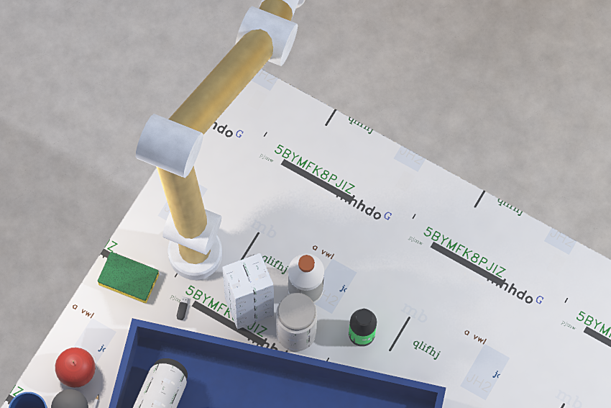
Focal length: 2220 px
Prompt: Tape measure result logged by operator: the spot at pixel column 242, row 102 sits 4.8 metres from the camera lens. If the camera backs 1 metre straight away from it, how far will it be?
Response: 5.8 metres

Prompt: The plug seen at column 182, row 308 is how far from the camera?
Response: 4.63 metres

